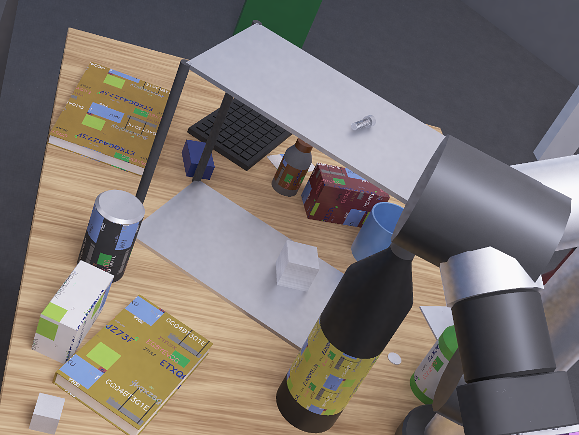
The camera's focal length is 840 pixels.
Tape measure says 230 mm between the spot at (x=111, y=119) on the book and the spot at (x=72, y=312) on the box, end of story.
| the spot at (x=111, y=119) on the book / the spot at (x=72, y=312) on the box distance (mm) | 230 |
